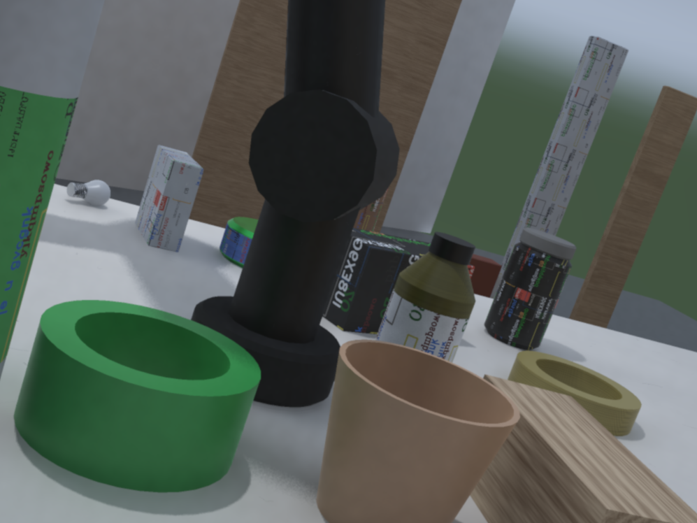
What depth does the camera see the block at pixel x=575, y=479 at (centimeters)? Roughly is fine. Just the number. 41
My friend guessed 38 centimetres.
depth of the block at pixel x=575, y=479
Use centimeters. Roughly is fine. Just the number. 41
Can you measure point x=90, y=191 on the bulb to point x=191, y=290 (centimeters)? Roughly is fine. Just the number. 21
